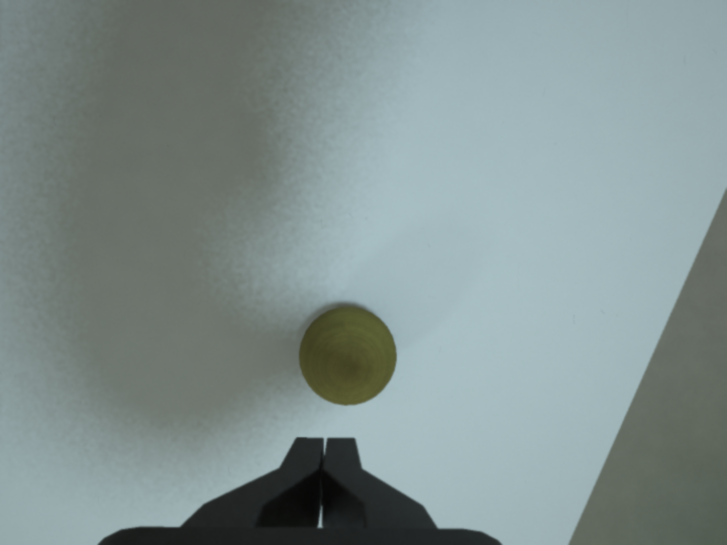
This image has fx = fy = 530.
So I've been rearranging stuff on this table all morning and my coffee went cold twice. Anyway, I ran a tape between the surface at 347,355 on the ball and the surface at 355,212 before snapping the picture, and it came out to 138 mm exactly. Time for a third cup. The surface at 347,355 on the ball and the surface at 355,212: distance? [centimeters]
13.8 cm

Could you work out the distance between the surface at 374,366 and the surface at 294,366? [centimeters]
10.8 cm

